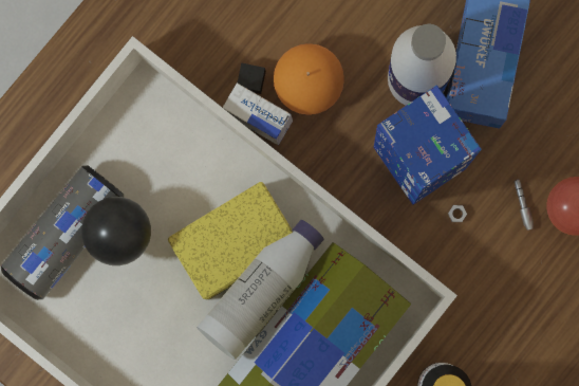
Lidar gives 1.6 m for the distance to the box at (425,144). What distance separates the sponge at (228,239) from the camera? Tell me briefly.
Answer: That's 1.76 m.
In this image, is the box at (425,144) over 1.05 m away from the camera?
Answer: yes
